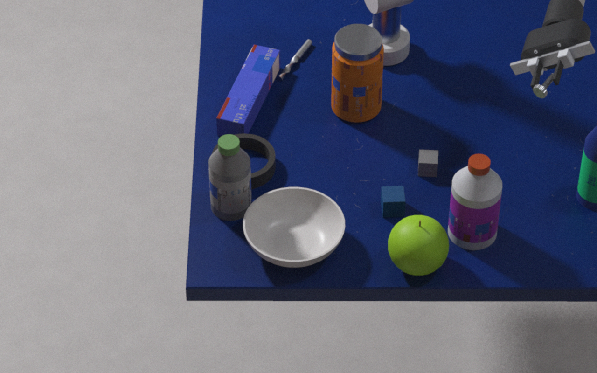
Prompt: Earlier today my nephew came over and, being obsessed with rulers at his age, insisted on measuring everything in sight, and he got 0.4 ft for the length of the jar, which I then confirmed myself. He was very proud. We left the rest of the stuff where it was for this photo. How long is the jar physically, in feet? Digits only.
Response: 0.4

